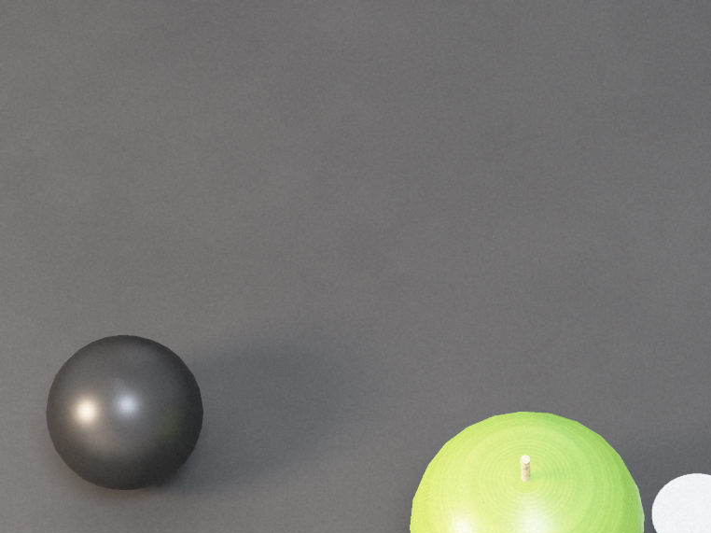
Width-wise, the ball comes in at 4 centimeters.
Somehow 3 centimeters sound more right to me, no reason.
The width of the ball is 4 centimeters.
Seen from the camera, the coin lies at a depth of 101 centimeters.
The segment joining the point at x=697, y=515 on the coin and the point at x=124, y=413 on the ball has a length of 16 centimeters.
